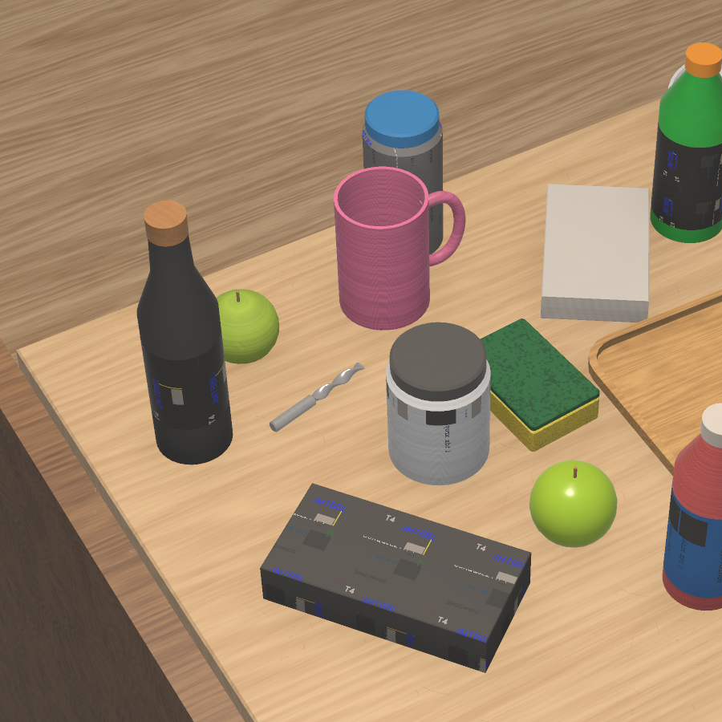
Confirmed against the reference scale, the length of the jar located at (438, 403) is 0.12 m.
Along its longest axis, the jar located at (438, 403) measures 0.12 m.
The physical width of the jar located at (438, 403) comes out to 0.07 m.
